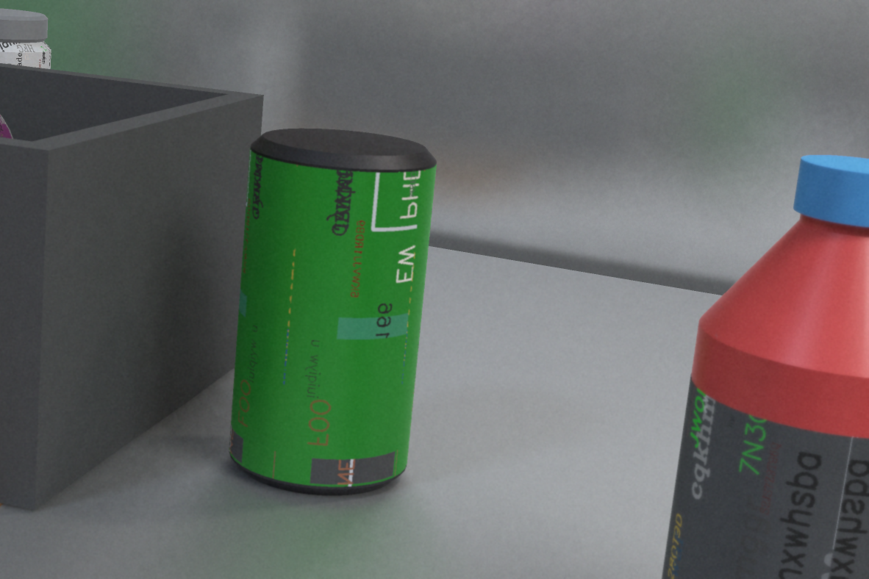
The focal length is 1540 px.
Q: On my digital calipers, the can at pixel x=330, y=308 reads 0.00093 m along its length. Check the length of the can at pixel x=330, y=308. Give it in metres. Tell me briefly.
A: It looks closer to 0.13 m, so I'd double-check that 0.00093 m.
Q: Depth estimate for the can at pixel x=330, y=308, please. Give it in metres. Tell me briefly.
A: Looks like 0.524 m.
